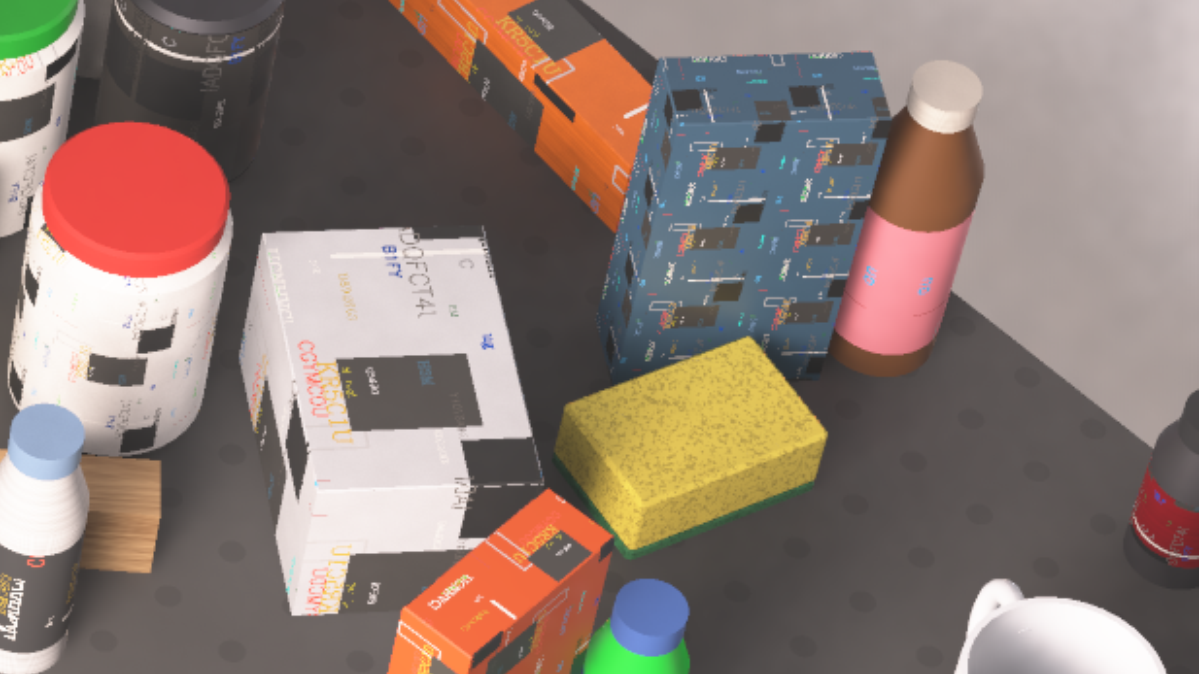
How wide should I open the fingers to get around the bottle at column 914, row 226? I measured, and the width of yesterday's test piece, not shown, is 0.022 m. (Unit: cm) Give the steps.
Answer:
Depth: about 301.2 cm
Edges: (869, 206), (967, 234)
Apparent span = sqrt((967 - 869)^2 + (234 - 206)^2) = 102 px
Focal length: about 7040 px
Real span = depth * apparent span / focal length = 301.2 * 102 / 7040 = 4.4 cm
